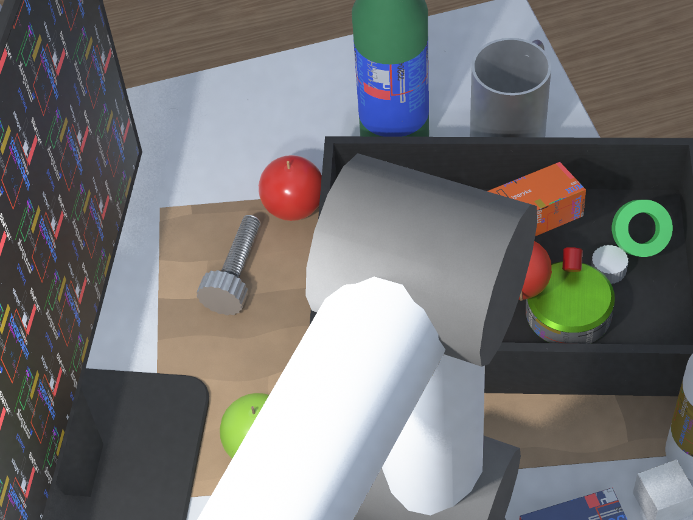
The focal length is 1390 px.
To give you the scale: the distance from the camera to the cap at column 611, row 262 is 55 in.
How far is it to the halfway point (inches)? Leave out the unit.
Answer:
27.5
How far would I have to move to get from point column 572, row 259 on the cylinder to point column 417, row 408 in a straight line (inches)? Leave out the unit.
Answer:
18.2
